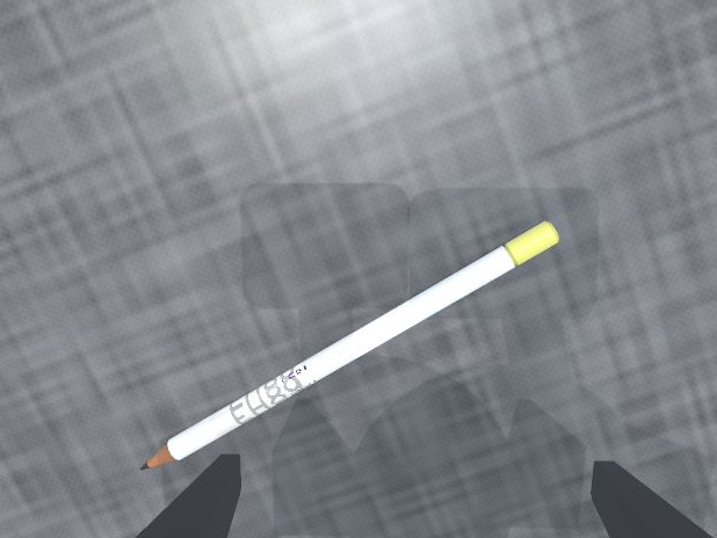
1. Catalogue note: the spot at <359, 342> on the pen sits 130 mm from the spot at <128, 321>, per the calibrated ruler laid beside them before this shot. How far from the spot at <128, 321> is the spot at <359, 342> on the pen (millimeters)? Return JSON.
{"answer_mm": 130}
